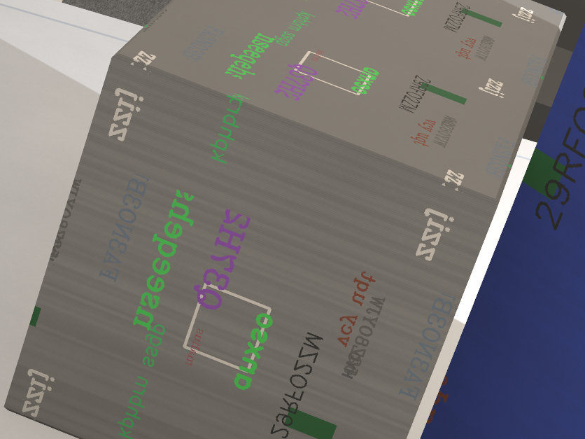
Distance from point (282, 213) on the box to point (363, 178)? about 1.5 cm
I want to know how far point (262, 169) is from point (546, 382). about 6.6 cm
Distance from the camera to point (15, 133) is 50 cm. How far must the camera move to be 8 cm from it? 42 cm
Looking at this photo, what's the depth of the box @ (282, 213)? about 36.6 cm
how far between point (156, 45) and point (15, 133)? about 13.4 cm
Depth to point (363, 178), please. about 36.1 cm
